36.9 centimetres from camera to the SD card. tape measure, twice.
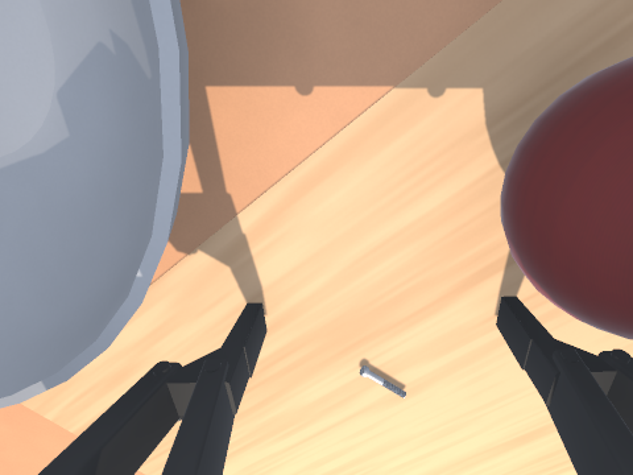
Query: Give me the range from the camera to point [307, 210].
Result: 11.9 centimetres.
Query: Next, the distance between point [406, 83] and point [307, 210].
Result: It comes to 5.2 centimetres.
